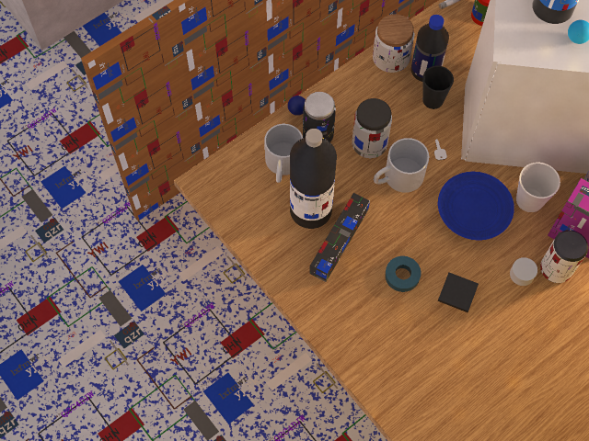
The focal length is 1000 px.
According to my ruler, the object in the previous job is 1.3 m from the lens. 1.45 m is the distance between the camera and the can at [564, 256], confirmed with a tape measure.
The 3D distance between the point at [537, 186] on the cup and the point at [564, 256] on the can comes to 0.17 m.
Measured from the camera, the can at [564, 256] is 1.45 m away.
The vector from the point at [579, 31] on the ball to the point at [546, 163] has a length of 0.29 m.
